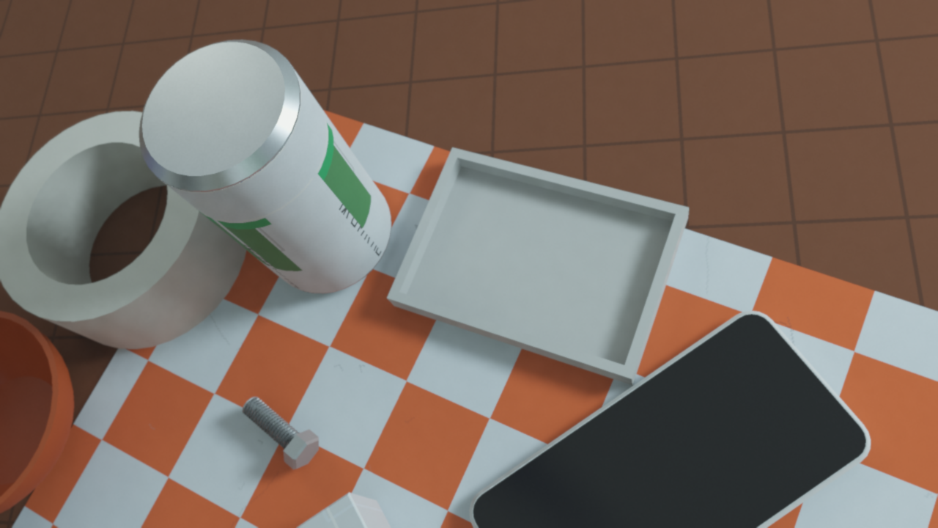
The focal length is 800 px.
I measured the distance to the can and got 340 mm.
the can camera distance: 340 mm
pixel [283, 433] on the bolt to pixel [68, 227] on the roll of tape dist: 199 mm
